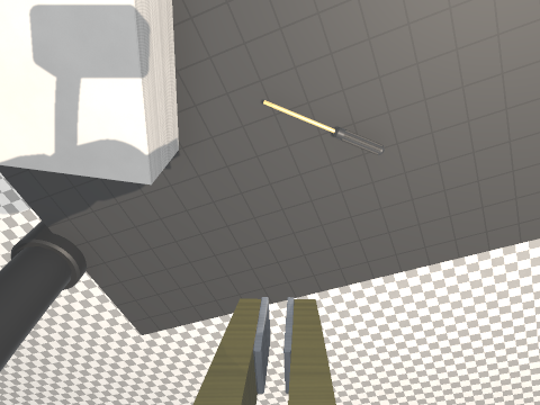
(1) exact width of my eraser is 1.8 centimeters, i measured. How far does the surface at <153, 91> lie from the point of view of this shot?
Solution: It's 35.1 centimeters away.
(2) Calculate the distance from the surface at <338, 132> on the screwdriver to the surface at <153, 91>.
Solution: Approximately 18.3 centimeters.
